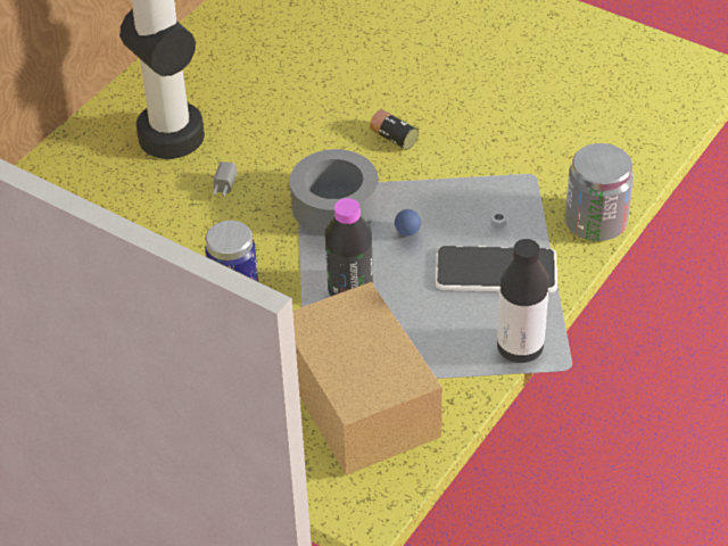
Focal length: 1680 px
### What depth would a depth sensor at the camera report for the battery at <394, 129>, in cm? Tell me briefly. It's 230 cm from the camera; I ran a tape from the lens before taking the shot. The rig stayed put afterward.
230 cm from the camera.

